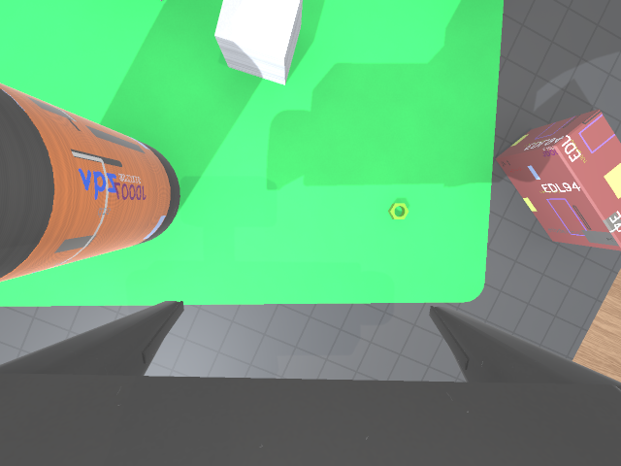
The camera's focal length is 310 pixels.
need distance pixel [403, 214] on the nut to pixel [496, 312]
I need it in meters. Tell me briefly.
About 0.09 m apart.
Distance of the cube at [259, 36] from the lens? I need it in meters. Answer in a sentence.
I'd say 0.142 m.
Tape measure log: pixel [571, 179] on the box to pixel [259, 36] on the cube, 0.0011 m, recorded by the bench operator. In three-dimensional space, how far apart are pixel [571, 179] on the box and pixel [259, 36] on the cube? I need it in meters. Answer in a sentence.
I think there's been a mix-up: it looks like 0.164 m, not 0.0011 m.
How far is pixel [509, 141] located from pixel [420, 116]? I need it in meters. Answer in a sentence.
That's roughly 0.058 m.
